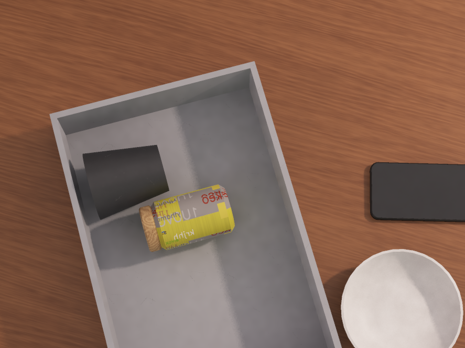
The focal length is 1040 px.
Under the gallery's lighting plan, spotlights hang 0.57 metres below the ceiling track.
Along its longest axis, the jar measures 0.11 metres.
